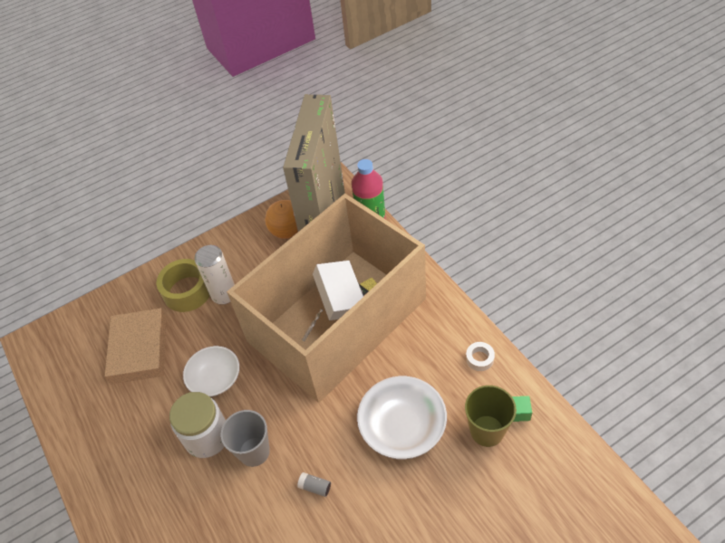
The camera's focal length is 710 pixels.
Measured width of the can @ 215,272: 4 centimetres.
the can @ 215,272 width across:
4 centimetres
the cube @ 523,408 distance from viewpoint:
95 centimetres
